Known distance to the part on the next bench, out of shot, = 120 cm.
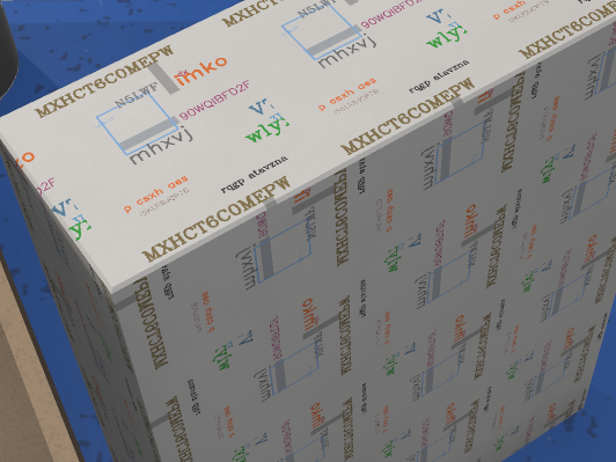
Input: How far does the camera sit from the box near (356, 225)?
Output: 28.8 cm
